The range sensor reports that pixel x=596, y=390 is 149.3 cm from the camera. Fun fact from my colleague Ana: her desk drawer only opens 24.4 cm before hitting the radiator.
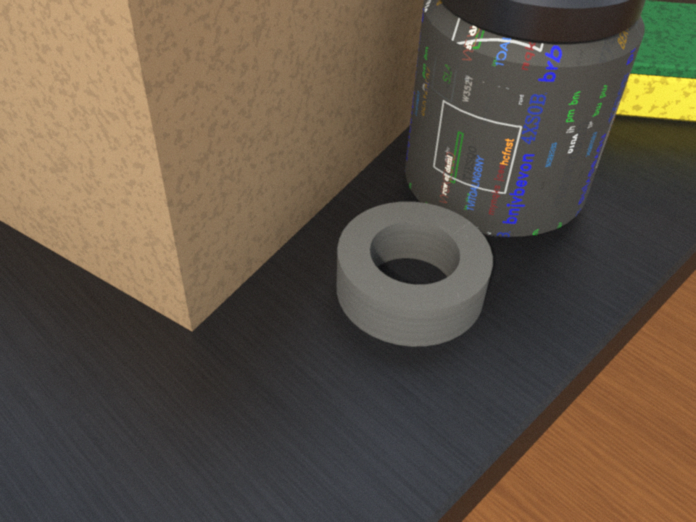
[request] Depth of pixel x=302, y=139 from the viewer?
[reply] approximately 34 cm
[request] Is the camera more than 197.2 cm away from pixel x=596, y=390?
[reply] no
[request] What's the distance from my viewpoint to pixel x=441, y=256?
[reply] approximately 35.3 cm
